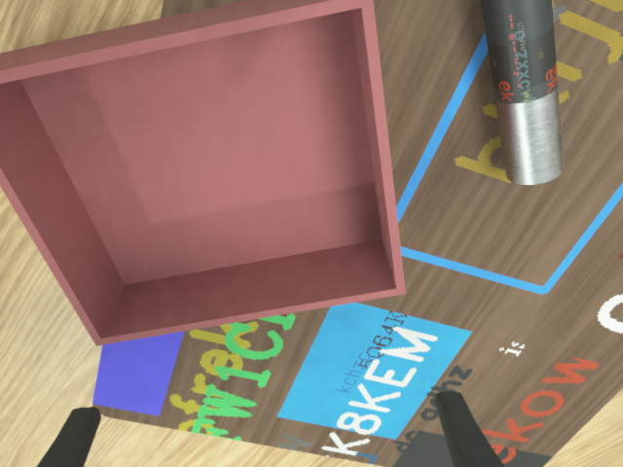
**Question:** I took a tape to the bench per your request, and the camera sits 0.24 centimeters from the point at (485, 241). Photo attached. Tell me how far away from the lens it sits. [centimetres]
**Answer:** I think there's been a mix-up: it looks like 19.8 centimeters, not 0.24 centimeters.

